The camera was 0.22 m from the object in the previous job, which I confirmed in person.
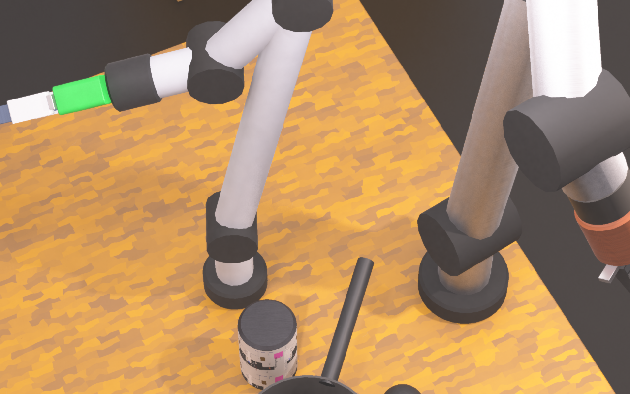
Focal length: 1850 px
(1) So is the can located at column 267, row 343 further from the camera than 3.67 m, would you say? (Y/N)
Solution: N.
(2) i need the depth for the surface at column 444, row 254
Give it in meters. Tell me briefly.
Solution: The depth is 2.33 m.
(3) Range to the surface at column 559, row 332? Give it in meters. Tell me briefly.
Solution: Close to 2.43 m.
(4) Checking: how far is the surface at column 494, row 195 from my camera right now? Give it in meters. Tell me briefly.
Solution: The depth is 2.21 m.
